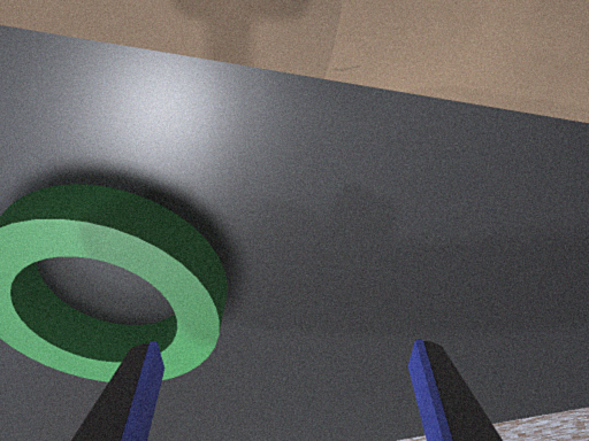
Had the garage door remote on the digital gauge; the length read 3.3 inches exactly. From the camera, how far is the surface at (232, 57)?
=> 6.1 inches
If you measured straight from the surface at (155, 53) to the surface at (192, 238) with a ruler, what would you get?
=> 3.2 inches
